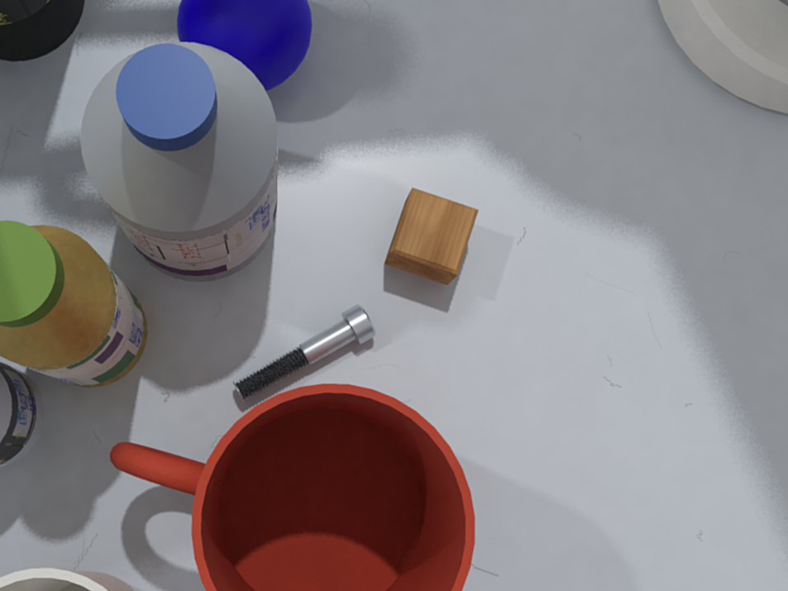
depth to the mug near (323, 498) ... 444 millimeters.
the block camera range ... 435 millimeters.
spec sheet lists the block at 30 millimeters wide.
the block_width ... 30 millimeters.
